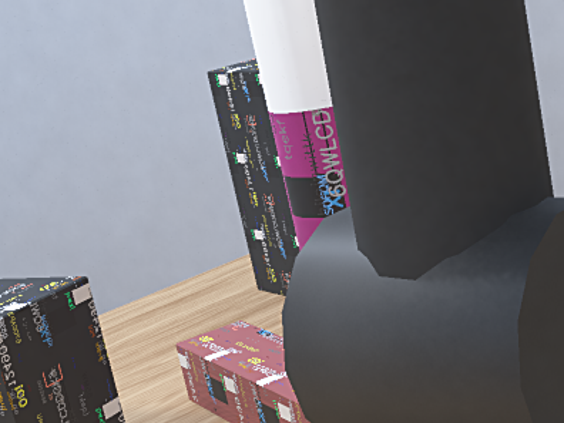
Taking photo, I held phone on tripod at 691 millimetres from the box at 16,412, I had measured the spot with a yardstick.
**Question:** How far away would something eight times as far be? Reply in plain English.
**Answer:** That would be 5528 millimetres.

